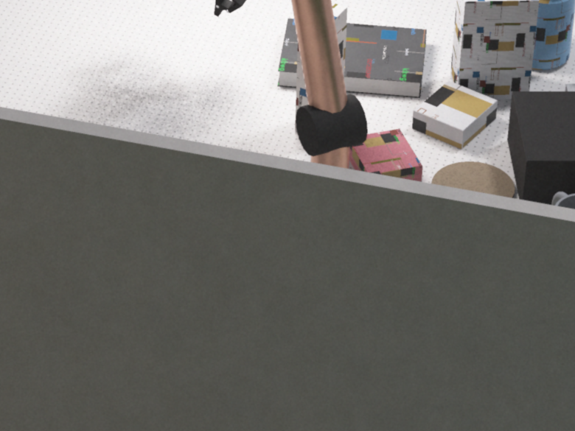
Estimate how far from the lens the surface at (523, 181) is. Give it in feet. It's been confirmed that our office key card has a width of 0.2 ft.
9.7 ft.
